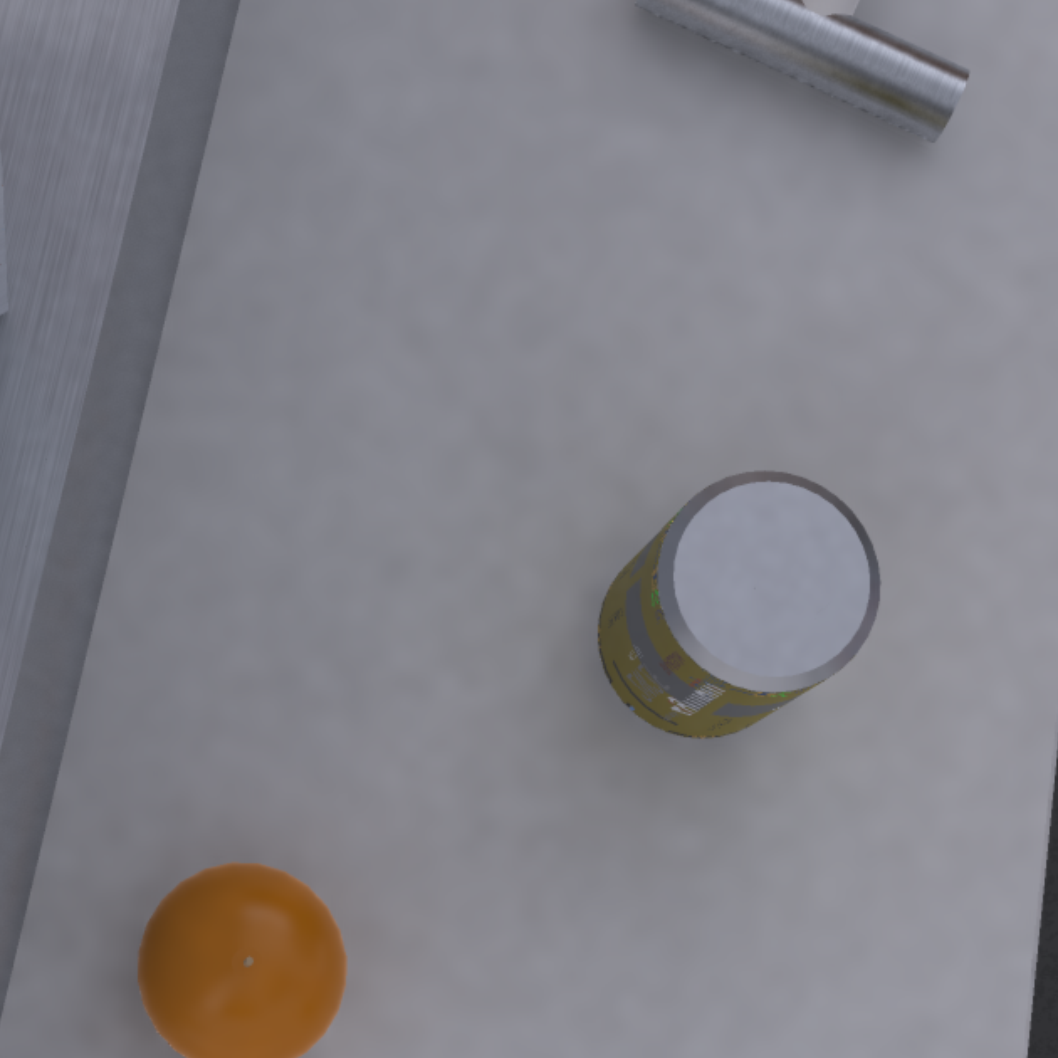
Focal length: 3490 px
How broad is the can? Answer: about 6.3 cm
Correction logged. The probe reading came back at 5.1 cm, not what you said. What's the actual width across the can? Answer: 5.1 cm
